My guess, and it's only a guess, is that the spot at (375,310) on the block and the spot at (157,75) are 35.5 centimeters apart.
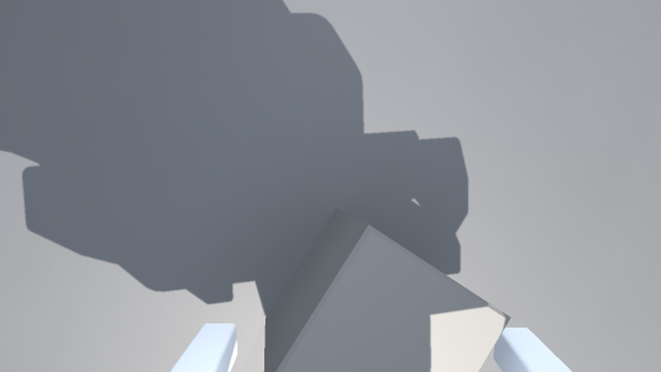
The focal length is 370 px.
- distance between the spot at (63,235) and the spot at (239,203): 5.2 centimeters
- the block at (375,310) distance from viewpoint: 8.3 centimeters
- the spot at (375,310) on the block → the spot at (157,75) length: 9.4 centimeters
